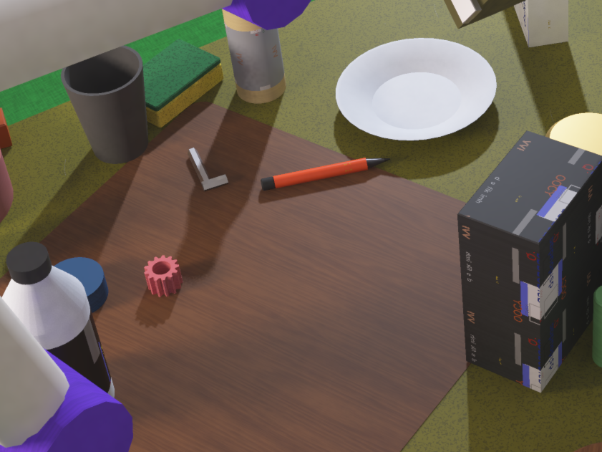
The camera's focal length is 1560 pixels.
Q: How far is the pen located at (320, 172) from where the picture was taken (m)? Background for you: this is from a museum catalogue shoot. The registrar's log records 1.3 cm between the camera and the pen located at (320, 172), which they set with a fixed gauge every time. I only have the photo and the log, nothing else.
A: I think there's been a mix-up: it looks like 1.349 meters, not 1.3 cm.
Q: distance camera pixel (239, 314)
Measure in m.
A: 1.252 meters
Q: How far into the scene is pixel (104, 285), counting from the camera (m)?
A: 1.273 meters
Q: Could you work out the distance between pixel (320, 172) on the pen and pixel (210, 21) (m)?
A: 1.845 meters
